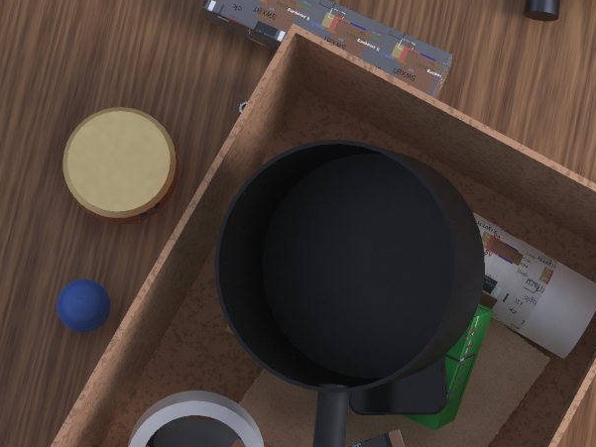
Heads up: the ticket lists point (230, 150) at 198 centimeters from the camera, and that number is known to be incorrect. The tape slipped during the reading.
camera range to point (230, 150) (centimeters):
166
